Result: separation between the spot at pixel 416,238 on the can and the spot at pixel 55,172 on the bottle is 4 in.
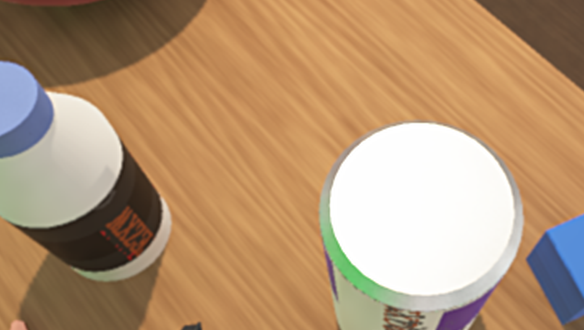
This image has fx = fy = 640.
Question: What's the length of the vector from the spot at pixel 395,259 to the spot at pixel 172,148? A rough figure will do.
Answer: 6 in

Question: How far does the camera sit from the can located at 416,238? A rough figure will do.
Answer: 6 in

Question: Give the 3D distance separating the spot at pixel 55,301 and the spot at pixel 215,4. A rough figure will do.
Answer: 6 in

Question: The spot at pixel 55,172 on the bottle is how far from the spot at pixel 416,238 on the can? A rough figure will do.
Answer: 4 in

